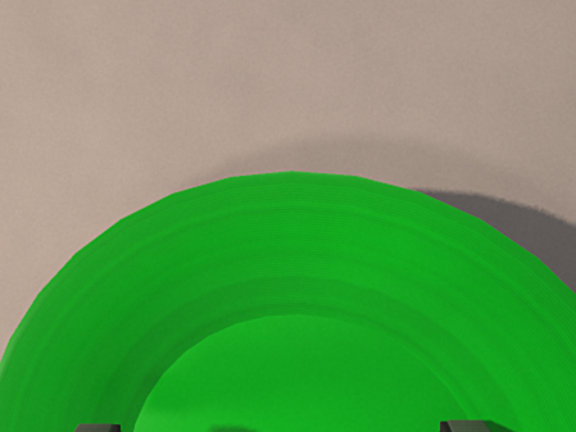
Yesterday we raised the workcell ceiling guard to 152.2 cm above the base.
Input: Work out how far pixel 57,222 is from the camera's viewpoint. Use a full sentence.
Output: The distance between the lens and pixel 57,222 is 18.9 cm.
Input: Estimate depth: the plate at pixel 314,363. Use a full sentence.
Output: The camera is separated from the plate at pixel 314,363 by 17.7 cm.
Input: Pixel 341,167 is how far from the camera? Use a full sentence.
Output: Along the camera's viewing axis, pixel 341,167 is 17.7 cm out.
